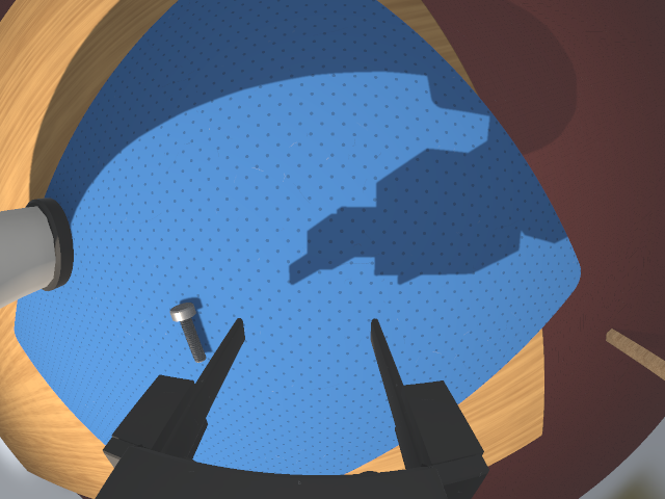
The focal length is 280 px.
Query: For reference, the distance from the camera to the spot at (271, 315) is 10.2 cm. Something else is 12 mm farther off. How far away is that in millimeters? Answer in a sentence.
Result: It works out to 114 mm.
